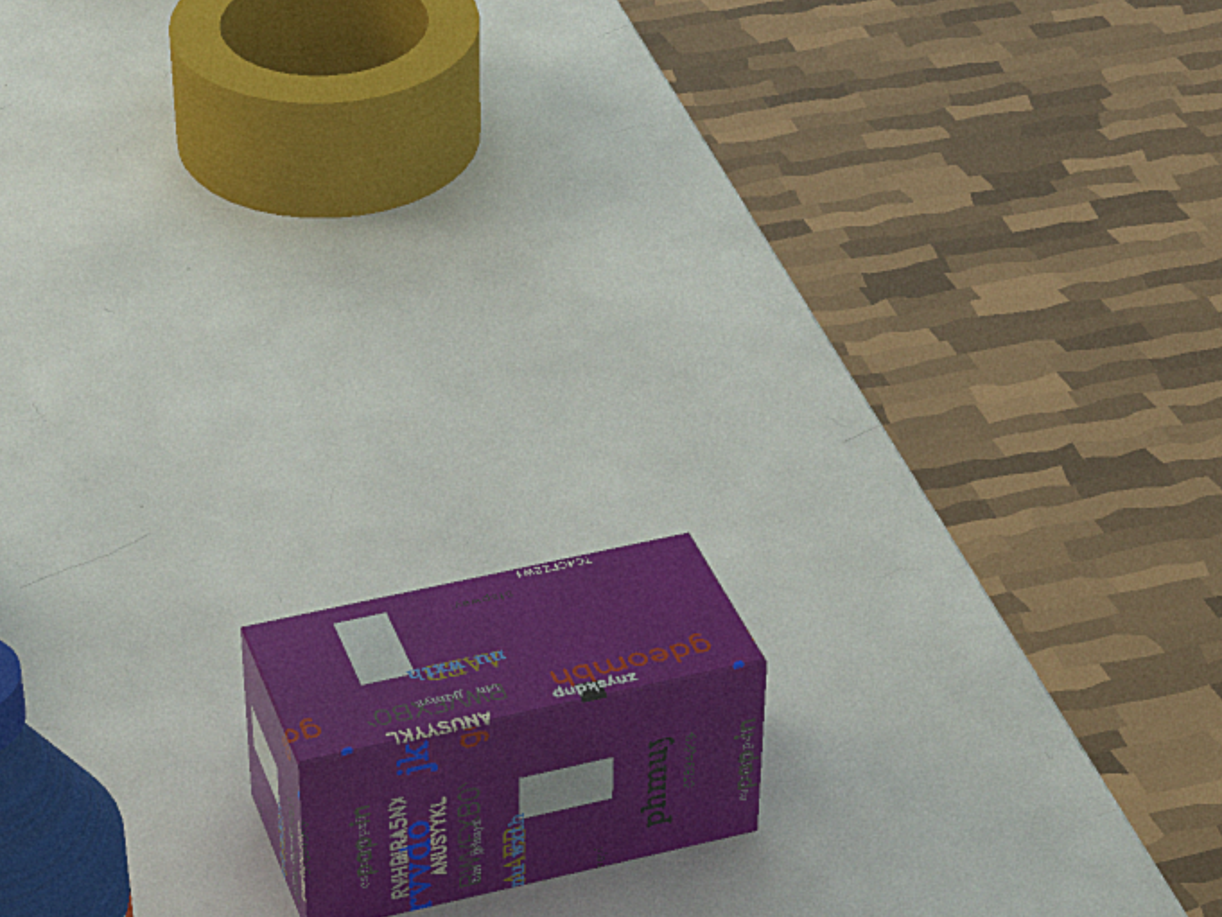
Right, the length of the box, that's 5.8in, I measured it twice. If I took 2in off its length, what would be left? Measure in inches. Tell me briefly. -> That would be 3.8in.
